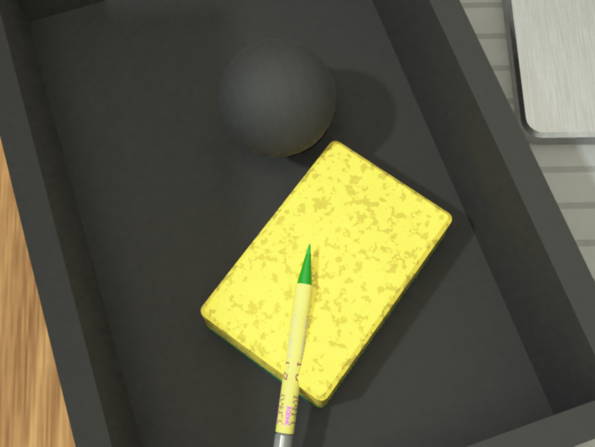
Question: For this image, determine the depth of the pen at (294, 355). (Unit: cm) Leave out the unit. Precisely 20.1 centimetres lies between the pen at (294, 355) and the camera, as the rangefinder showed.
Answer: 20.1

